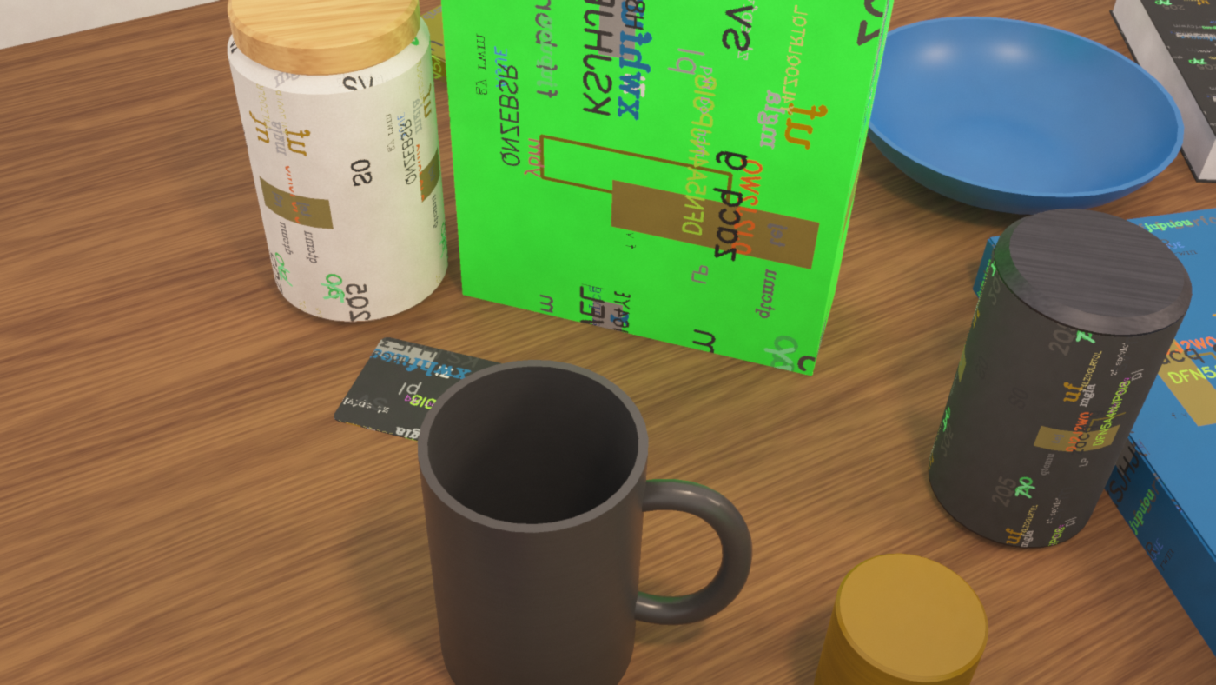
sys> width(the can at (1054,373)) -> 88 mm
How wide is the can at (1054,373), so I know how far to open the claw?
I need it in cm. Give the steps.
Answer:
True size = 8.8 cm (as stated)
There's nothing to calculate: the width is 8.8 cm.
